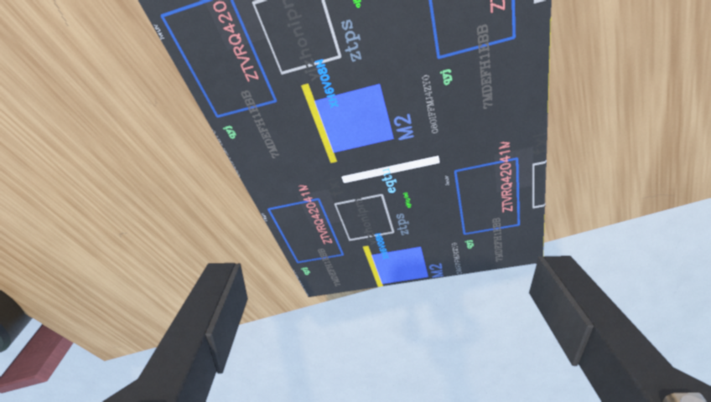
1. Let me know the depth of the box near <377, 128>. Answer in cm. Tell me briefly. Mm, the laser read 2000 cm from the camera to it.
About 12.6 cm, going by the photo. Is 2000 cm a typo?
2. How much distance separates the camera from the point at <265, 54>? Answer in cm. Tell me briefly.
Approximately 11.2 cm.
